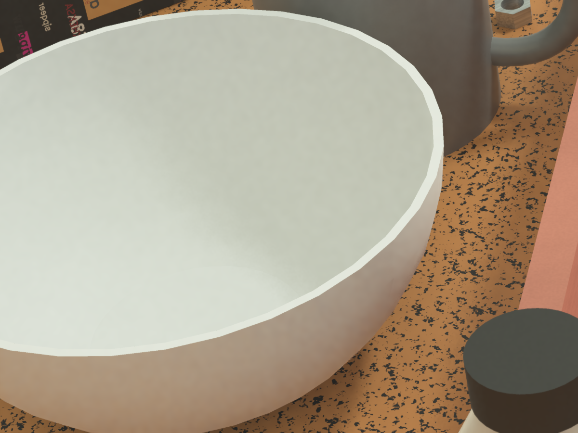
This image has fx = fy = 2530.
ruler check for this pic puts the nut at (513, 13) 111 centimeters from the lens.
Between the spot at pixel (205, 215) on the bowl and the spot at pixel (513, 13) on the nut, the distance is 18 centimeters.
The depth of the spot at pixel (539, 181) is 102 centimeters.
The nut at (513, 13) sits 111 centimeters from the camera.
